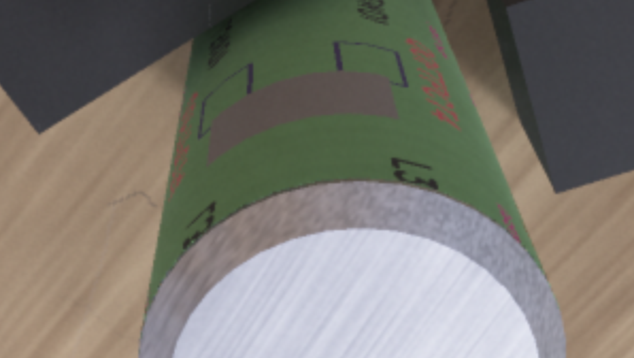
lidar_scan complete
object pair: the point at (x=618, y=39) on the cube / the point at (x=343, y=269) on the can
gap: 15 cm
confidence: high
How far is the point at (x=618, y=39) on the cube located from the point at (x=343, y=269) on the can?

15 cm.

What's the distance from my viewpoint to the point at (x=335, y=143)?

20.5 cm.

